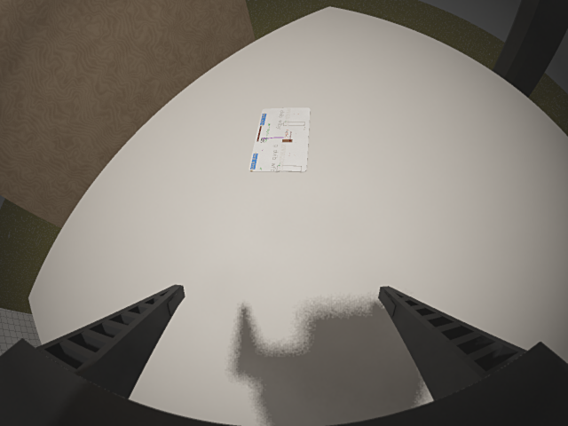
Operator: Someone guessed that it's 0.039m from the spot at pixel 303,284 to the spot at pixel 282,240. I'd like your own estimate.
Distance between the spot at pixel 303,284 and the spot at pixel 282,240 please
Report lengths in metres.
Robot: 0.038m
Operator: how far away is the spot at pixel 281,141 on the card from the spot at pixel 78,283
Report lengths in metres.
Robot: 0.295m
